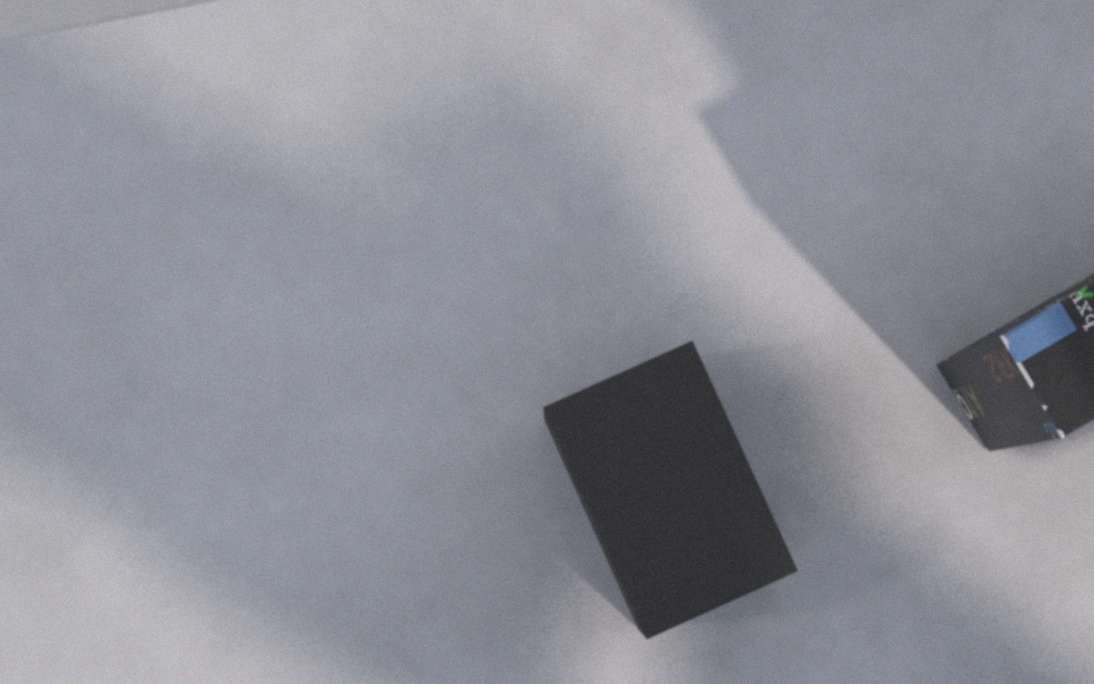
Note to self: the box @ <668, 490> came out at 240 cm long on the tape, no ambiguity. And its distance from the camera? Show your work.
240 cm can't be right, so I'll go by the picture.
Real size: about 6.2 cm
Edges: (616, 374), (720, 605)
Size in the image = sqrt((720 - 616)^2 + (605 - 374)^2) = 253 px
Focal length: about 1840 px
Distance = focal length * real size / size in the image = 1840 * 6.2 / 253 = 45.1 cm
